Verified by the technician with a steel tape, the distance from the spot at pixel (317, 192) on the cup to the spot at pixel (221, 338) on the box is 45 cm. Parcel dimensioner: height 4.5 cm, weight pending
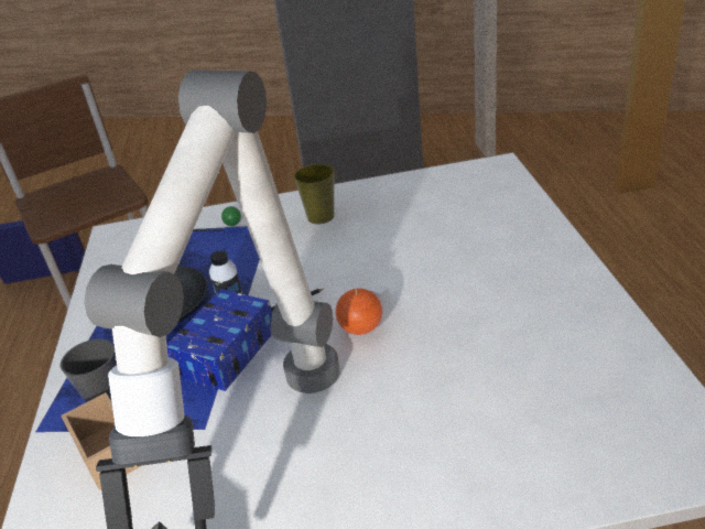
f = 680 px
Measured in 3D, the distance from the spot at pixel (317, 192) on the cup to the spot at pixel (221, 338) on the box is 45 cm.
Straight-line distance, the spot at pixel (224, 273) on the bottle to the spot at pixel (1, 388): 179 cm.
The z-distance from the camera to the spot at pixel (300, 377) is 106.4 cm.
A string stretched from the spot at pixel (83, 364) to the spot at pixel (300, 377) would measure 36.1 cm.
